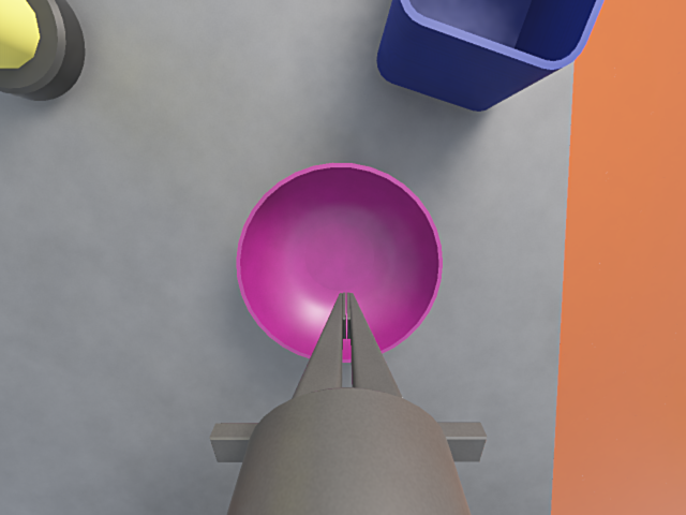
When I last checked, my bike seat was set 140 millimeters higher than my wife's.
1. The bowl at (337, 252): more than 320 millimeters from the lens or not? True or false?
False
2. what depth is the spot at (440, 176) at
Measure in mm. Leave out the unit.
259
